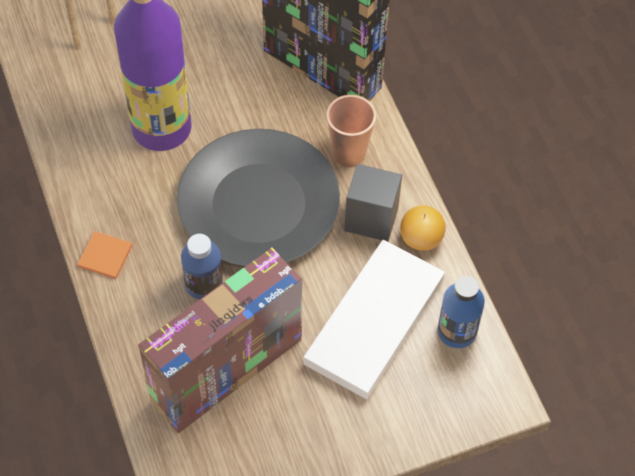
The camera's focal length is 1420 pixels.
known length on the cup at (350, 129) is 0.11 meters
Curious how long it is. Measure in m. 0.11 meters.
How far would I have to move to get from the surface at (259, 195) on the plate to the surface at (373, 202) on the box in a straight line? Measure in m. 0.19 meters.
